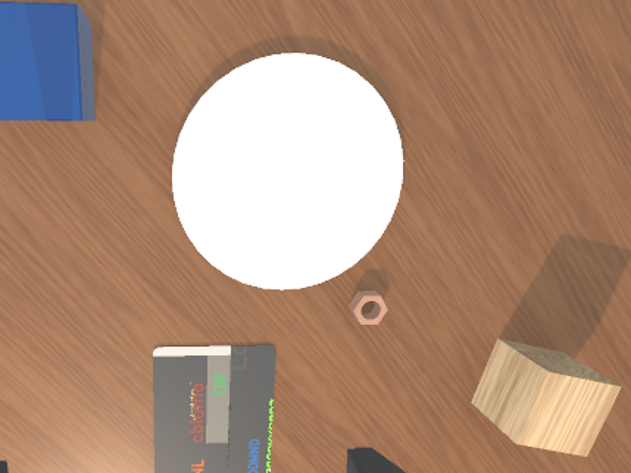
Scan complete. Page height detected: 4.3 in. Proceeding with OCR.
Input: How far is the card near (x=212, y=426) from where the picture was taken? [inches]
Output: Roughly 9.1 in.
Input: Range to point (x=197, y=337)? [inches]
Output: Roughly 8.7 in.
